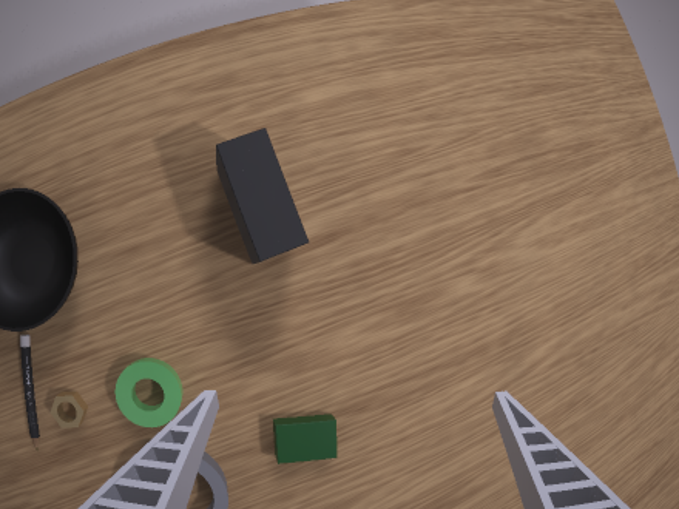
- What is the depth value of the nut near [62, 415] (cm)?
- 37.4 centimeters
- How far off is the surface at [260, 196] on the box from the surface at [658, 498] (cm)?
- 81.9 centimeters
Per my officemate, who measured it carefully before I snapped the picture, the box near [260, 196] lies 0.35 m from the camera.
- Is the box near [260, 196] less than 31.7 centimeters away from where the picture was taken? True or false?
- false
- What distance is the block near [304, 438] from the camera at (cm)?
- 41.9 centimeters
